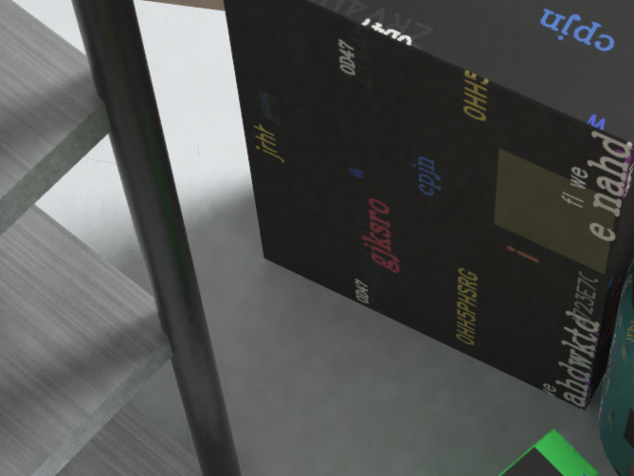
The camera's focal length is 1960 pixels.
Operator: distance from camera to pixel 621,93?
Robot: 24.8 inches.
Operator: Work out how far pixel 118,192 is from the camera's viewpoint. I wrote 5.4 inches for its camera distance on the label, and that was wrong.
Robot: 34.2 inches.
